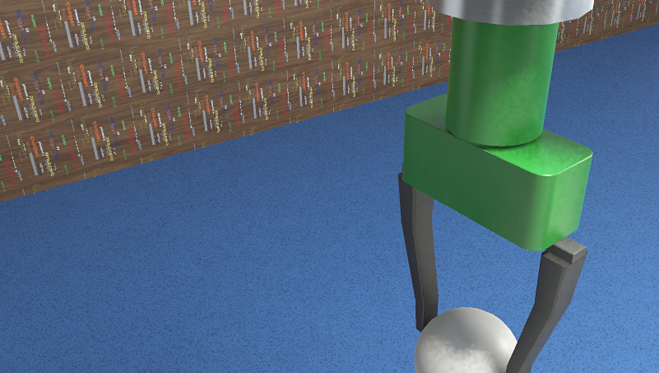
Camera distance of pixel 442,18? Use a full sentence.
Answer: The depth at pixel 442,18 is 353.1 centimetres.
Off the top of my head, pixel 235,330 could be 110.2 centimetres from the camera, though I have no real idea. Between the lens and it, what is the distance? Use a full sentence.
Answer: Pixel 235,330 has a depth from the camera of 206.7 centimetres.
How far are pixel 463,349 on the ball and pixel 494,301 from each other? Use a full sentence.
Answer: As the crow flies, pixel 463,349 on the ball to pixel 494,301 is 181.9 centimetres.
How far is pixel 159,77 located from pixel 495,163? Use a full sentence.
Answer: The vector from pixel 159,77 to pixel 495,163 has a length of 271.6 centimetres.
